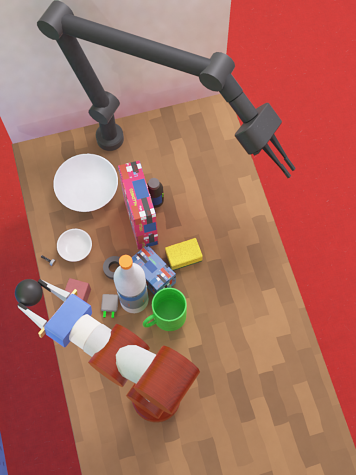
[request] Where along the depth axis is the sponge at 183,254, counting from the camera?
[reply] It's about 1.88 m away.
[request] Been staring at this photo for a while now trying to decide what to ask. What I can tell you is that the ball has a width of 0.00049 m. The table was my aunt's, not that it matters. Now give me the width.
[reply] It looks closer to 0.06 m, so I'd double-check that 0.00049 m.
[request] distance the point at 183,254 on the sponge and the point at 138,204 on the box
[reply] Looks like 0.21 m.
